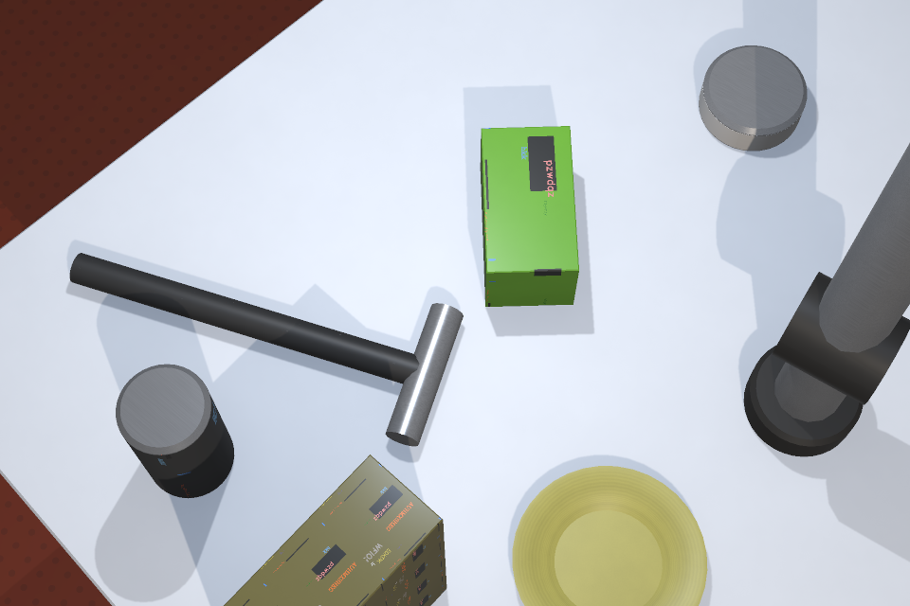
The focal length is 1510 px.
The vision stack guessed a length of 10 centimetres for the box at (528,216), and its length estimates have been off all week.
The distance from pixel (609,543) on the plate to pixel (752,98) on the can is 38.5 centimetres.
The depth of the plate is 111.9 centimetres.
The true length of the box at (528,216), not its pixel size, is 13.9 centimetres.
